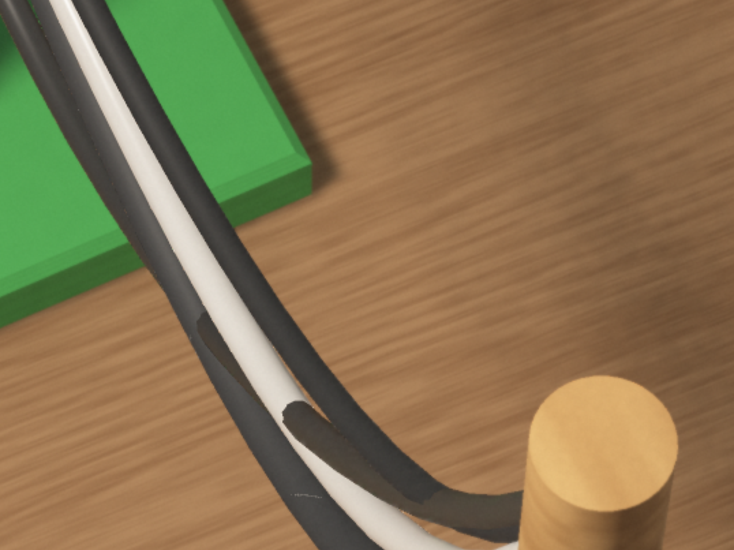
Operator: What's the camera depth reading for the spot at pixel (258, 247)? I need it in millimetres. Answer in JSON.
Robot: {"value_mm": 910}
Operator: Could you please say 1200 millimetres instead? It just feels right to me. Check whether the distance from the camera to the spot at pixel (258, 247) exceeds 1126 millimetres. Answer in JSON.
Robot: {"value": false}
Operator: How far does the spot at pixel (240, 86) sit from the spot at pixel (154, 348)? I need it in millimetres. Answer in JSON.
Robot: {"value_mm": 45}
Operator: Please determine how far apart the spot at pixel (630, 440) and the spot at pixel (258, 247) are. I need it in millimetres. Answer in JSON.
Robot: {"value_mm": 378}
